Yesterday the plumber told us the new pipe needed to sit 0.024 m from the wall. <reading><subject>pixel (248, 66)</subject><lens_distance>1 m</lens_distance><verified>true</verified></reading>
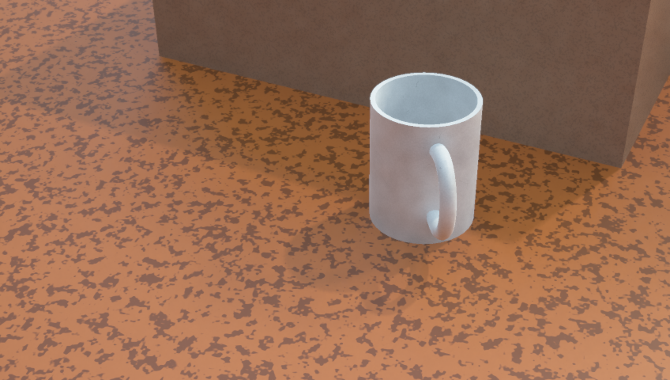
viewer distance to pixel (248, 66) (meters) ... 1
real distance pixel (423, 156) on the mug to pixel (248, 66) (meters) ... 0.327
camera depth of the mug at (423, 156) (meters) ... 0.729
